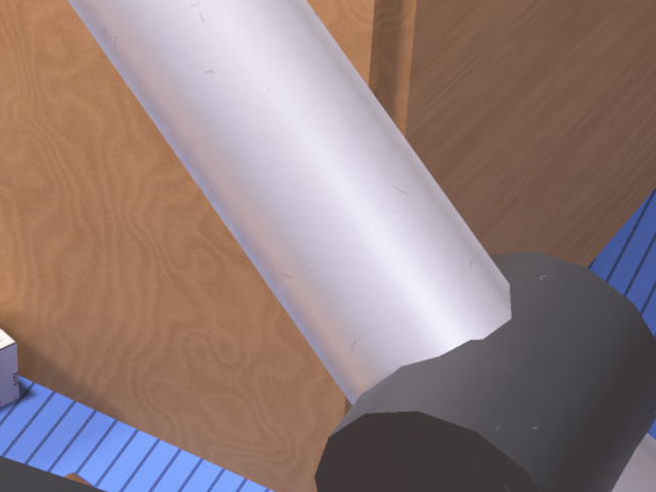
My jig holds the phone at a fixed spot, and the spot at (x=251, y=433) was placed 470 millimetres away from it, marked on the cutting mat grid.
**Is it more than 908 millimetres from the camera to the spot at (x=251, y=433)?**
no

